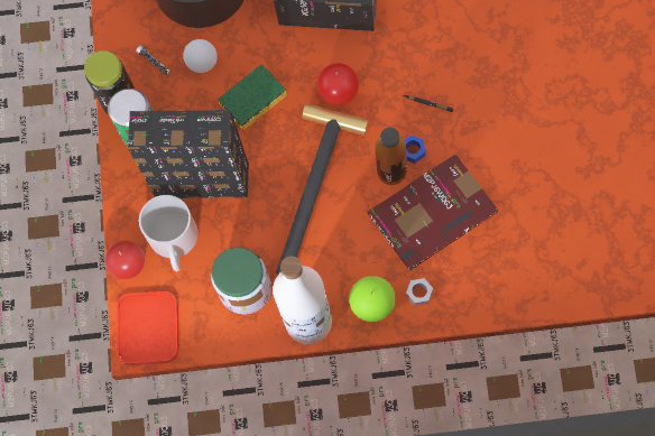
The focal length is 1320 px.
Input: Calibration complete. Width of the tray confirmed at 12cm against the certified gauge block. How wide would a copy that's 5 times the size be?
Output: 60cm
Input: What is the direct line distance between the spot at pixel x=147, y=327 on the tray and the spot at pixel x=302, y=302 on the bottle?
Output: 42cm
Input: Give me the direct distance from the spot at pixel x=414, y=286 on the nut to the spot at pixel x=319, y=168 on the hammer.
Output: 31cm
